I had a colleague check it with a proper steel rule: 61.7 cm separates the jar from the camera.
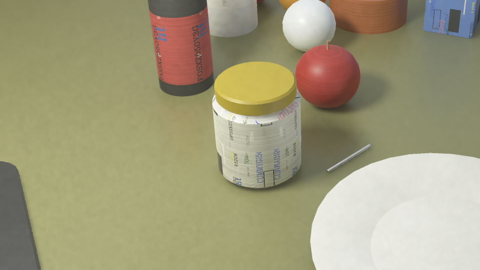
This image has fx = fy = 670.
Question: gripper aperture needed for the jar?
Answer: 8.3 cm

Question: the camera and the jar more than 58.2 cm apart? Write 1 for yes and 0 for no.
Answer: 1

